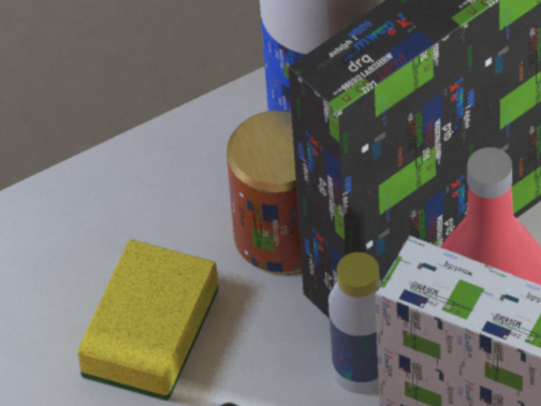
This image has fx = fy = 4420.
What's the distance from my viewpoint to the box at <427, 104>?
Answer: 10.2ft
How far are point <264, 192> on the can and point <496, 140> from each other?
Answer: 0.6ft
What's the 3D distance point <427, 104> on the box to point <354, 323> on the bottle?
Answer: 0.6ft
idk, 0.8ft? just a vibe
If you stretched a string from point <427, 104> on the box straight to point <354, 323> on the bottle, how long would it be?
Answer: 0.6ft
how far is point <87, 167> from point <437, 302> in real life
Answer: 1.6ft
